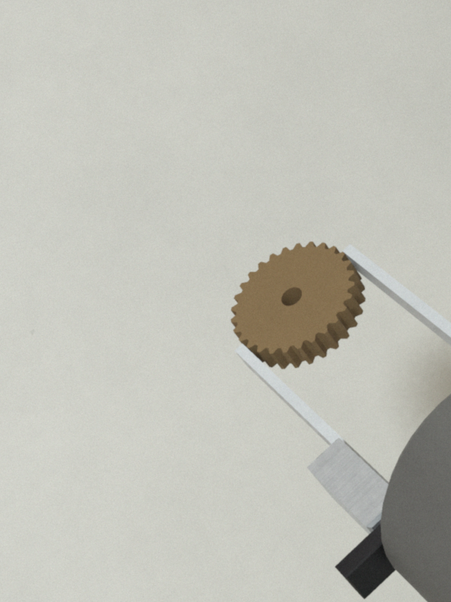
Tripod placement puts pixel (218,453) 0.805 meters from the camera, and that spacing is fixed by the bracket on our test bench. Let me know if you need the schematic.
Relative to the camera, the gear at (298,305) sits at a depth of 0.628 meters.
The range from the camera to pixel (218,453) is 0.805 meters.
